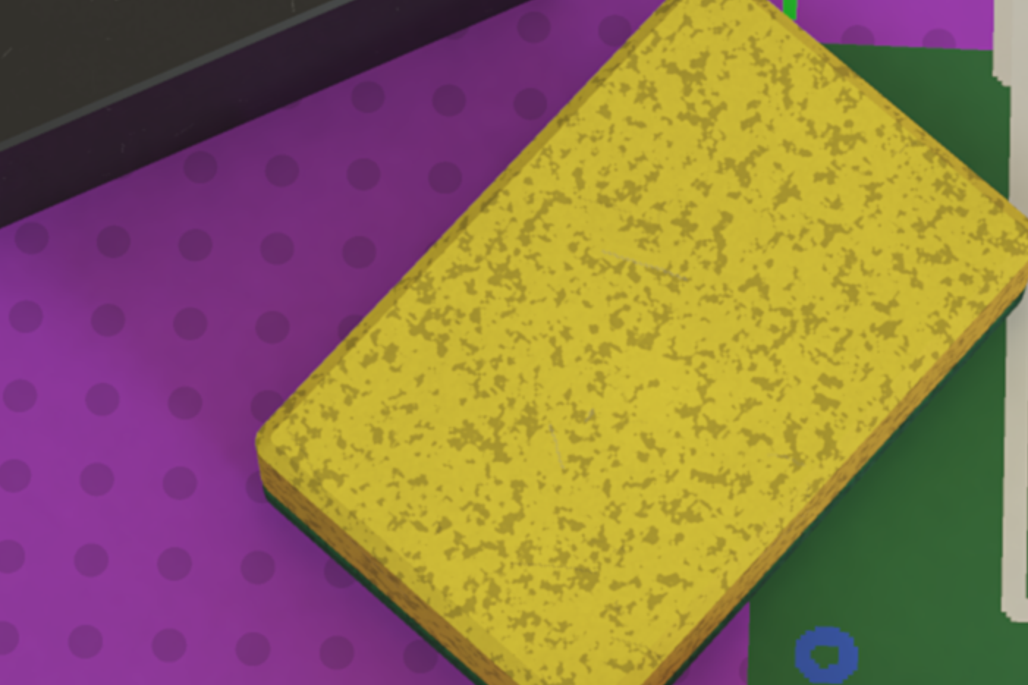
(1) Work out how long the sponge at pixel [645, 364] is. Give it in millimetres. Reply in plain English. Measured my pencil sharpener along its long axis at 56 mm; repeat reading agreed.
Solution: The overall length of the sponge at pixel [645, 364] works out to 89 mm.
